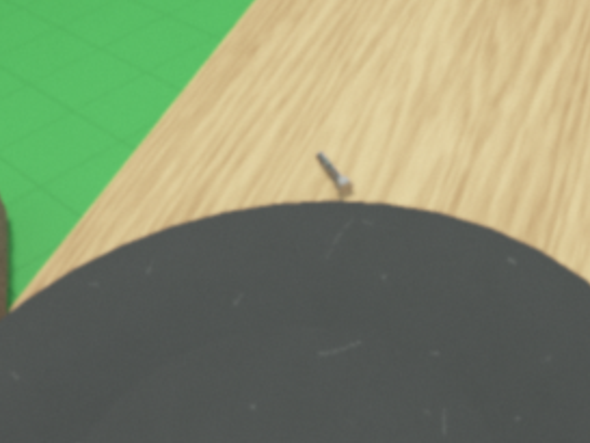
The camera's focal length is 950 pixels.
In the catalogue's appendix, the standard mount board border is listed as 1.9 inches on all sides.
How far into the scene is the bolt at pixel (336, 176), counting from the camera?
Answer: about 15 inches
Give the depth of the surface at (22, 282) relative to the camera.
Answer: about 14.5 inches
